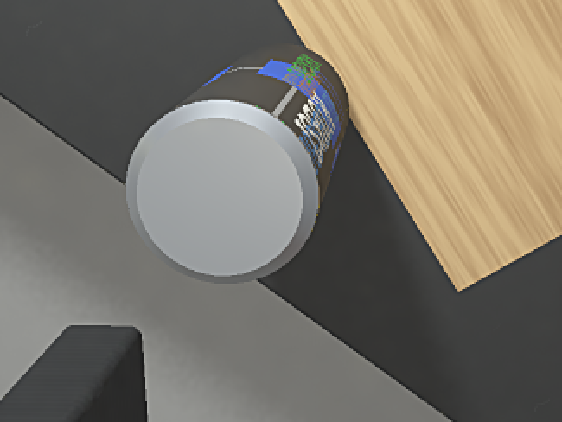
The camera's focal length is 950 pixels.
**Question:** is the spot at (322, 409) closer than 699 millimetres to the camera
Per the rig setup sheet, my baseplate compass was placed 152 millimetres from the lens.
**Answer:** Nope.

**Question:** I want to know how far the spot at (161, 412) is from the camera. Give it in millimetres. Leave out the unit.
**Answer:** 1131

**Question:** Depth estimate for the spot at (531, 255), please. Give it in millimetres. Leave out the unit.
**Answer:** 397

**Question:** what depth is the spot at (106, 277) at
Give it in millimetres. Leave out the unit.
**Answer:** 1091

